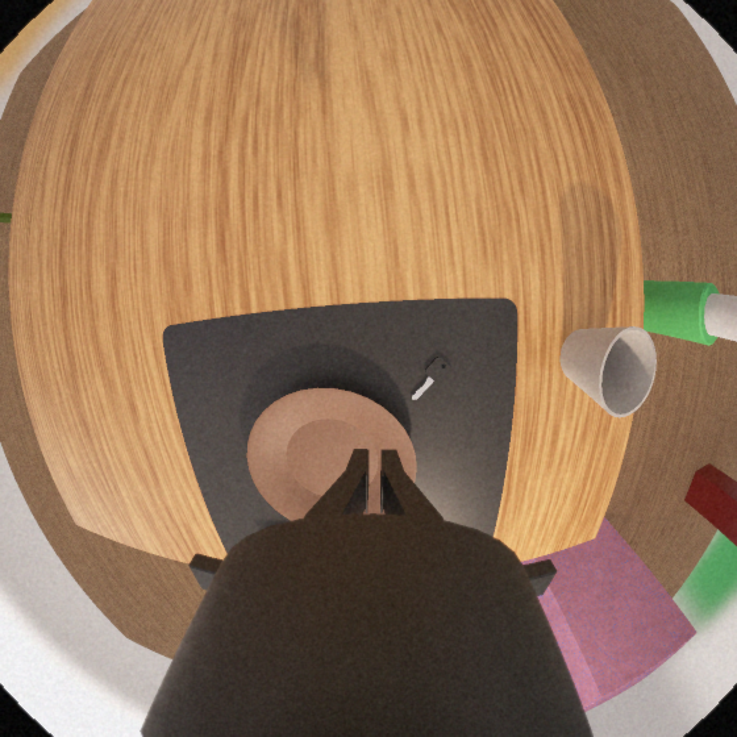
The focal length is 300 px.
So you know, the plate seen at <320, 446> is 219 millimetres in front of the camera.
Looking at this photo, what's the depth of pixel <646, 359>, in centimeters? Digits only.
14.7

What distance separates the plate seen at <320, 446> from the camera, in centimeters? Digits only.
21.9

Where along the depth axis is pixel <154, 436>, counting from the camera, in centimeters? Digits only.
22.8

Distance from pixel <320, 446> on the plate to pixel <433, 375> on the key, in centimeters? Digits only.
9.8

